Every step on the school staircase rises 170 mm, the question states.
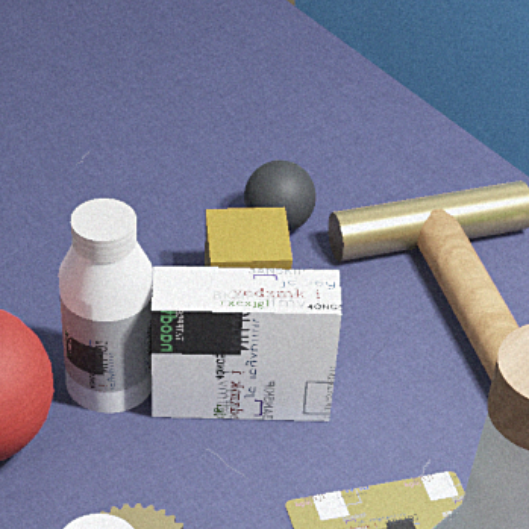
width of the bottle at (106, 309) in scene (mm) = 42
